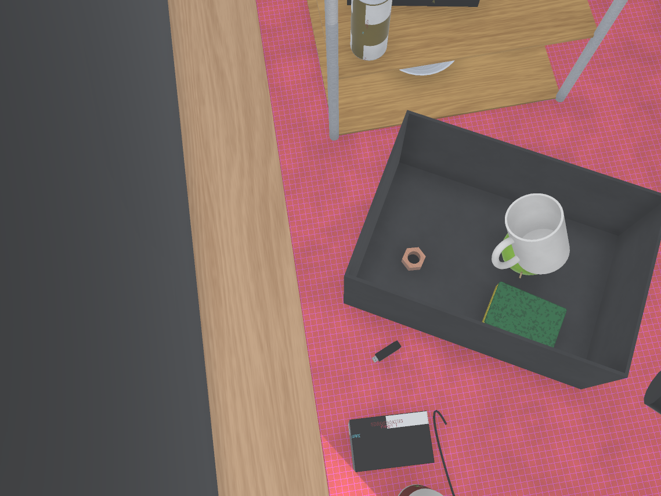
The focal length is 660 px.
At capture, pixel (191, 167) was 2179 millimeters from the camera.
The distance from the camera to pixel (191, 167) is 2179 millimeters.
